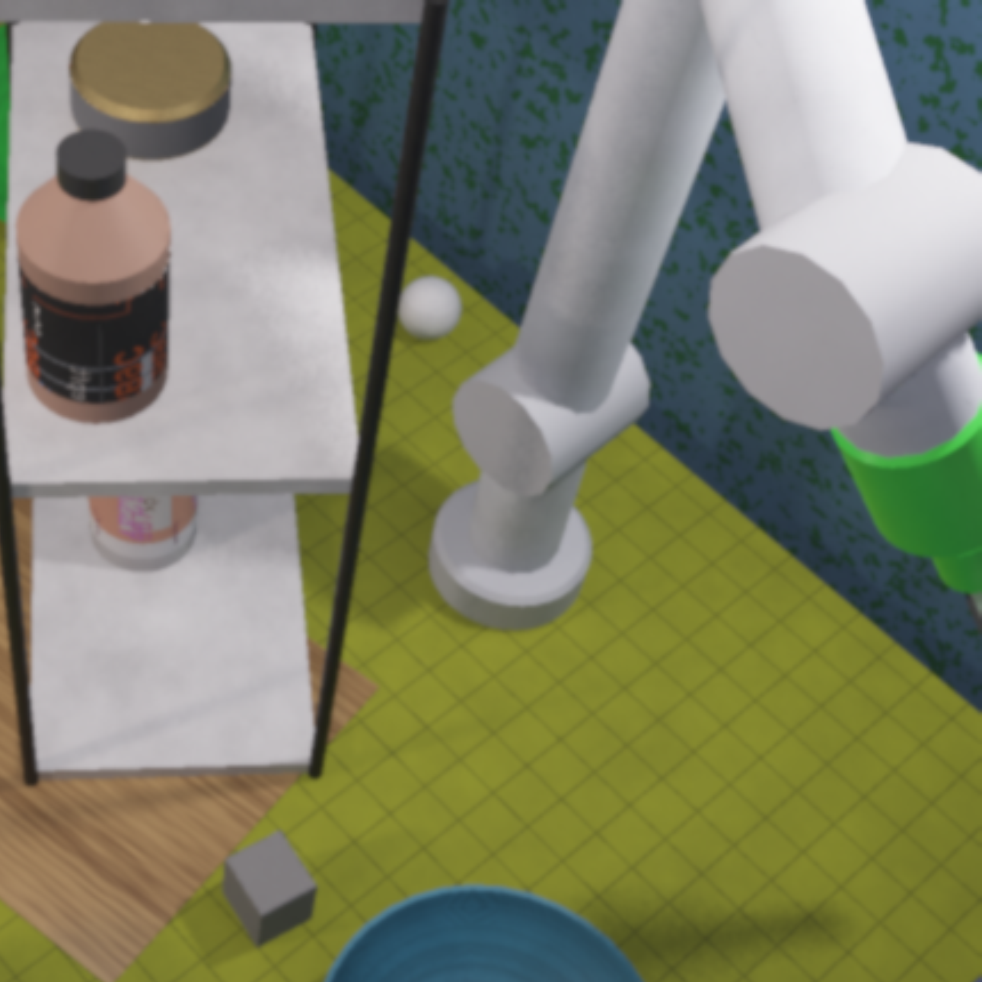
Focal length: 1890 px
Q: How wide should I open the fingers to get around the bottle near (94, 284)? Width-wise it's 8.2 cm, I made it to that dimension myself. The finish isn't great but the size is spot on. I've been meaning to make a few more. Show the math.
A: Physical size: about 8.2 cm (given)
So the width is 8.2 cm.
